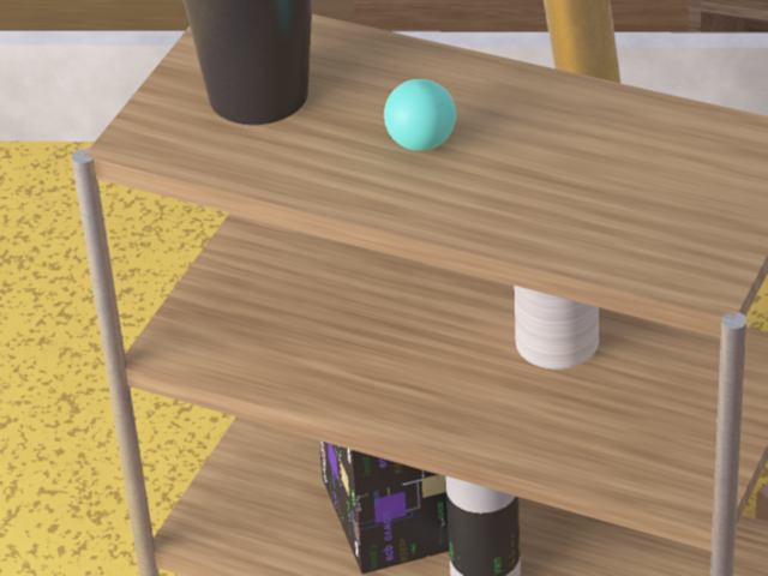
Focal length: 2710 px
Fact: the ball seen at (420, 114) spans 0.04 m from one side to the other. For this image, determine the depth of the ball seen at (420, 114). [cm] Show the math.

Actual span ≈ 4.0 cm (as stated)
Opposite edges: (385, 115), (455, 115)
Span in pixels = 455 - 385 = 70 px
Depth = focal length * actual span / span in pixels = 2710 * 4.0 / 70 = 154.9 cm
